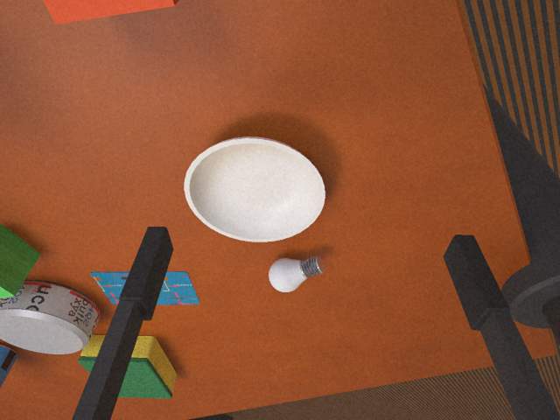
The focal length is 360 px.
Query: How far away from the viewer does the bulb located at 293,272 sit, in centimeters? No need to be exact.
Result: Depth: 26 centimeters.
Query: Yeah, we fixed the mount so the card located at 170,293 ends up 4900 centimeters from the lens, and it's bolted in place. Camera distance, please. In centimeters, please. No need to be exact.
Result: 4900 centimeters can't be right. It looks like about 33 centimeters.
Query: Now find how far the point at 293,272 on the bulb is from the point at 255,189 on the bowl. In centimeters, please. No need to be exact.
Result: It's about 8 centimeters.
